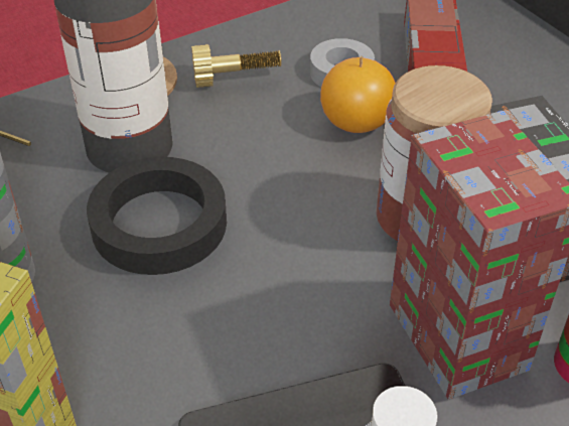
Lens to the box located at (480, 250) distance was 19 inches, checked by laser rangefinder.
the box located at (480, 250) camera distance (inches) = 19
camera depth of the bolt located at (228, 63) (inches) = 32
